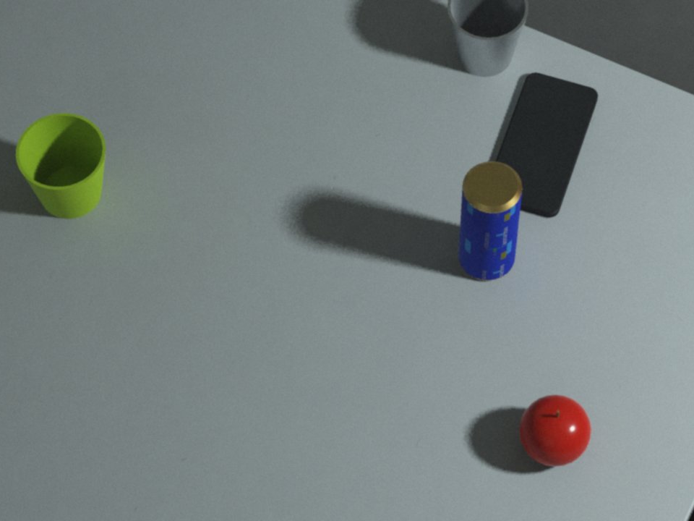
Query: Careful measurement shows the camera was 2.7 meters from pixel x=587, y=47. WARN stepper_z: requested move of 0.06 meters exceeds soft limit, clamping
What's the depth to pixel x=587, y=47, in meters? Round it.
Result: 2.7
